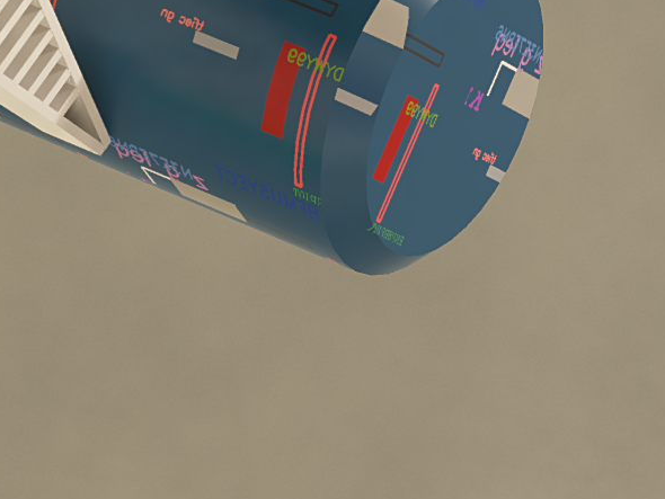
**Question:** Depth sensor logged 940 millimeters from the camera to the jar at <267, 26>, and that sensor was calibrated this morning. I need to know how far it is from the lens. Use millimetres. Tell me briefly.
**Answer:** Depth: 940 millimeters.

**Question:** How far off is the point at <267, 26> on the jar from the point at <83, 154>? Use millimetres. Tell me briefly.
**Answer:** 59 millimeters

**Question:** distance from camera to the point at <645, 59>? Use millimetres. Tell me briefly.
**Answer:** That's 1820 millimeters.

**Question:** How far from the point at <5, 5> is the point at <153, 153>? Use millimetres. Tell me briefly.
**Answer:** I get 55 millimeters.

